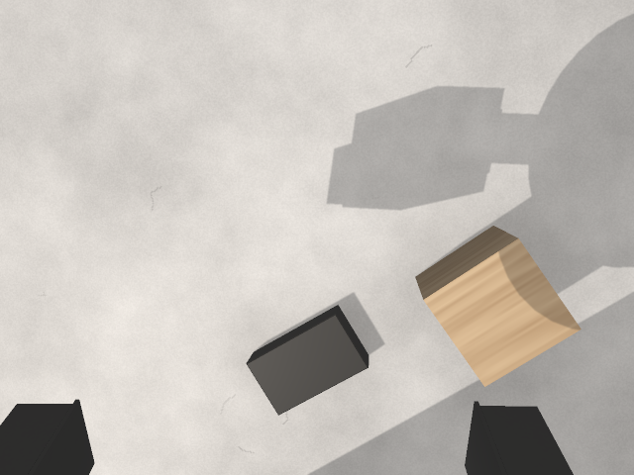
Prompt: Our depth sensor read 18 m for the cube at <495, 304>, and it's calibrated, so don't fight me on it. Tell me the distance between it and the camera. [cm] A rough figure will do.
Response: 18 m can't be right. It looks like about 18 cm.

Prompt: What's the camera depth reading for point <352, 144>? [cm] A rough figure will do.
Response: 21 cm

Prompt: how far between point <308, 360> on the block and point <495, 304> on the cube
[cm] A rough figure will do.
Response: 8 cm

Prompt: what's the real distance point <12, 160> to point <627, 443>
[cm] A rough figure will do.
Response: 29 cm

